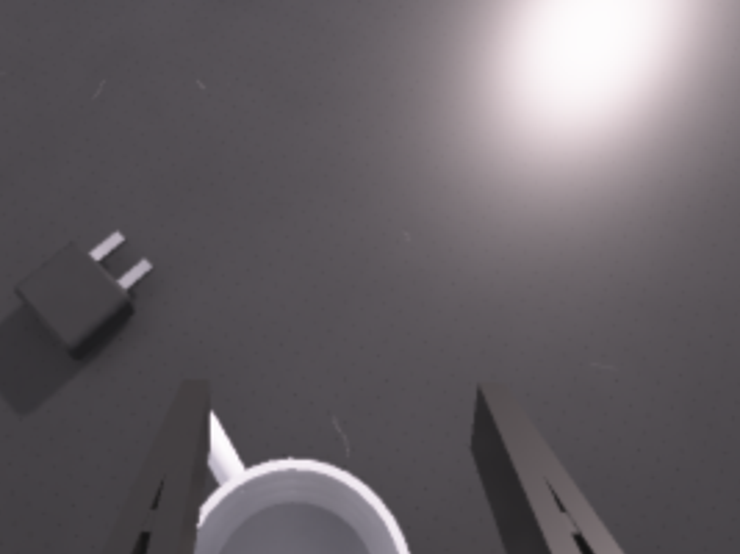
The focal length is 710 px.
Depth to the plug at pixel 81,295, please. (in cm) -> It's about 33 cm away.
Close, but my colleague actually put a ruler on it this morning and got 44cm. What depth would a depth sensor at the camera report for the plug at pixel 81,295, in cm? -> It's 44 cm away.
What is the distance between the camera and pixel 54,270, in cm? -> The camera is 44.5 cm from pixel 54,270.
